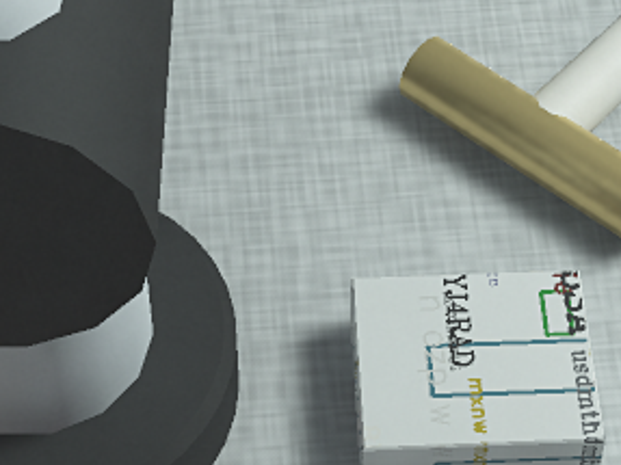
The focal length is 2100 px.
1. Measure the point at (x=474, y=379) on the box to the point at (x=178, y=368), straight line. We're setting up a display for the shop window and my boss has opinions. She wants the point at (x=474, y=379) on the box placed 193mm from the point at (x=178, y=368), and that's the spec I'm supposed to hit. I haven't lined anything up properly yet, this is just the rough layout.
Approximately 98mm.
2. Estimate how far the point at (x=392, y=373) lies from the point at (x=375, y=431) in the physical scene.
Approximately 24mm.
